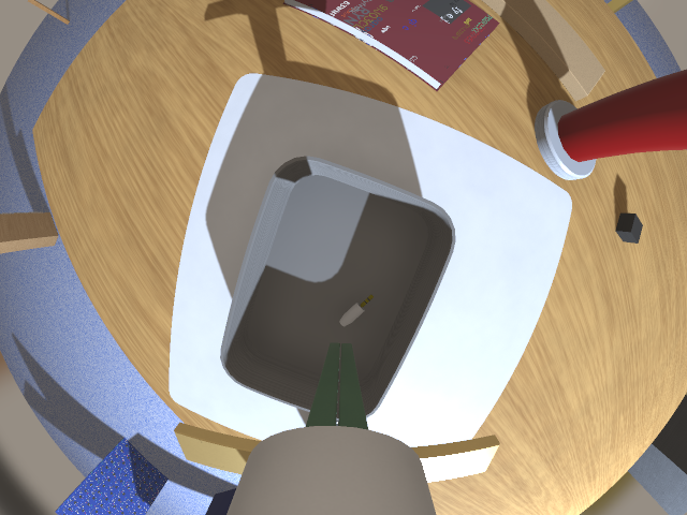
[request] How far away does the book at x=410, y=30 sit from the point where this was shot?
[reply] Around 189 mm.
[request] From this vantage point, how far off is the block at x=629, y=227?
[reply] Around 198 mm.
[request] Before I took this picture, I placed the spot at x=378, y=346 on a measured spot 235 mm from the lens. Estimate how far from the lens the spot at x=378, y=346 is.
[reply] 235 mm.
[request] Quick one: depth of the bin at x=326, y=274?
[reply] Around 227 mm.
